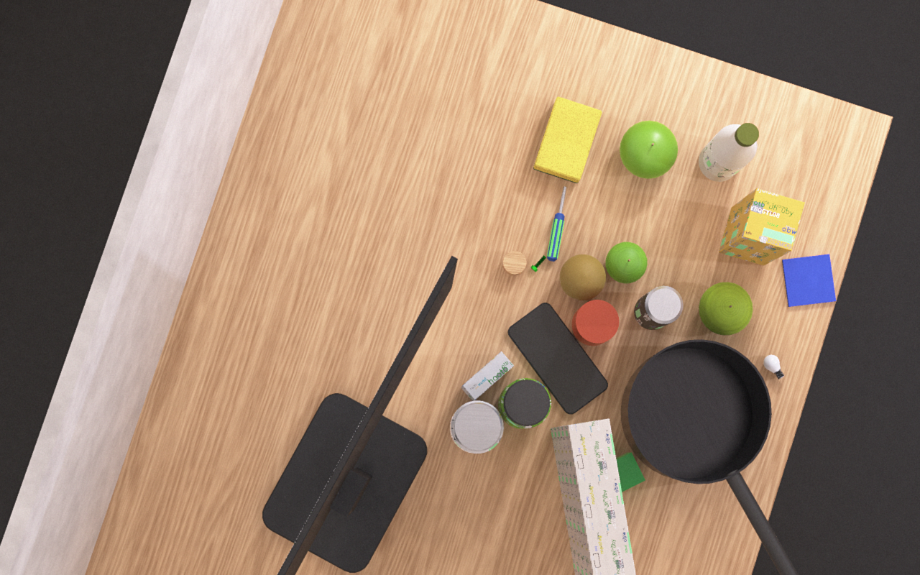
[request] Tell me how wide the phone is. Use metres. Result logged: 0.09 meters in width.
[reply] 0.09 meters
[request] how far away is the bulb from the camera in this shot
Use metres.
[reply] About 3.07 meters
